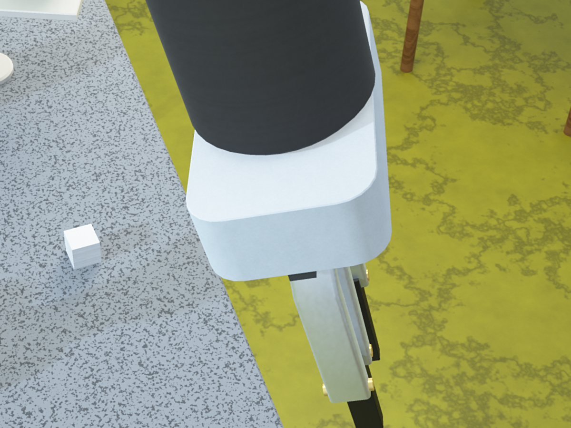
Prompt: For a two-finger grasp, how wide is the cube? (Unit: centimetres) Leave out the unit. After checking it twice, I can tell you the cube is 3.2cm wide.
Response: 3.2

